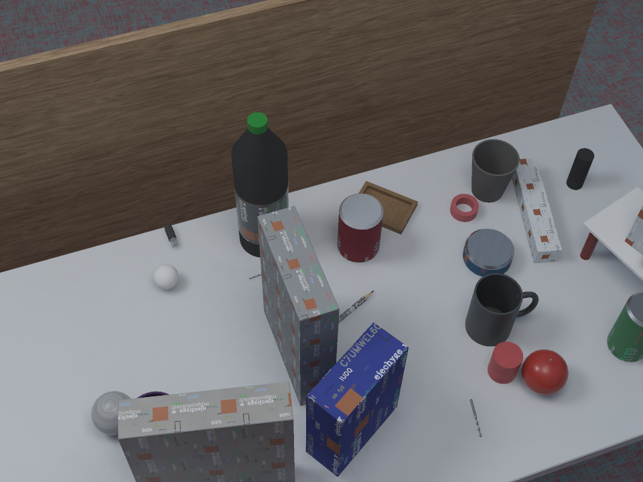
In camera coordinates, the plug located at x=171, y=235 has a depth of 1651 millimetres.
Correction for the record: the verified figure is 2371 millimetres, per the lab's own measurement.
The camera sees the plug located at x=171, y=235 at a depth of 2371 millimetres.
